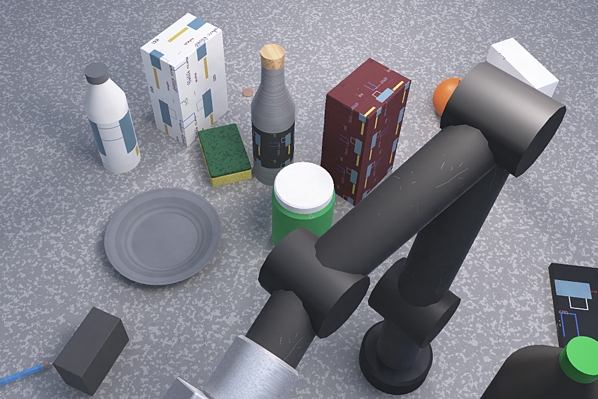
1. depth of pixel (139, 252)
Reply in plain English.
About 35 inches from the camera.
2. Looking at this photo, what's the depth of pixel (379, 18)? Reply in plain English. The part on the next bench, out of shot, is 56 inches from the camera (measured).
Roughly 47.8 inches from the viewpoint.
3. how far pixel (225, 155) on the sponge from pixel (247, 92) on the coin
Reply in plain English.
Around 6.4 inches, point to point.
